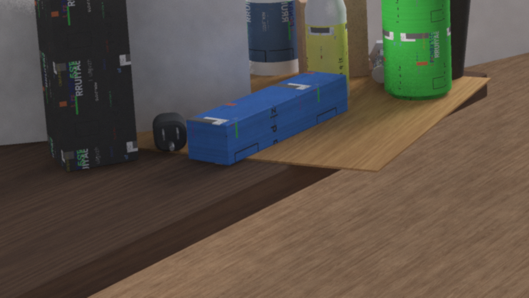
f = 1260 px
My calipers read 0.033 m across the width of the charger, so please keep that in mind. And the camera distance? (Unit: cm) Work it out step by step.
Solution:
True size ~ 3.3 cm (given)
Opposite edges: (153, 133), (186, 130)
Size in the image = sqrt((186 - 153)**2 + (133 - 130)**2) = 33 px
Distance = focal length * true size / size in the image = 1260 * 3.3 / 33 = 126.0 cm
